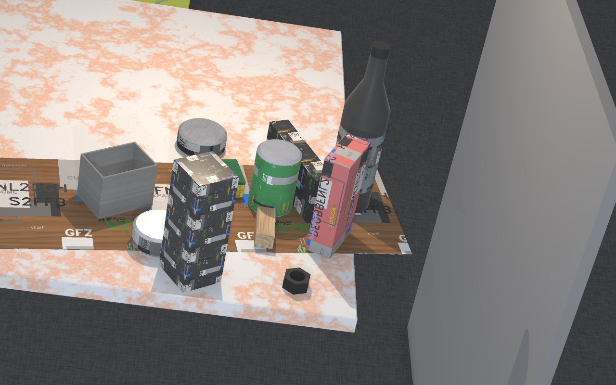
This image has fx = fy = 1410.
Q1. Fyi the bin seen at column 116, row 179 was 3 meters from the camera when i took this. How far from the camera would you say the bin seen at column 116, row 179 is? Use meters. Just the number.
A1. 3

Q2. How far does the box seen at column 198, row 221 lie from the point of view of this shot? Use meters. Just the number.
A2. 2.78

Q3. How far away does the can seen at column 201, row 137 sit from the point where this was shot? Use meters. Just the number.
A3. 3.28

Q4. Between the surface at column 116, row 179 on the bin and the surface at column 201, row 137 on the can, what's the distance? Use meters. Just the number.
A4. 0.34

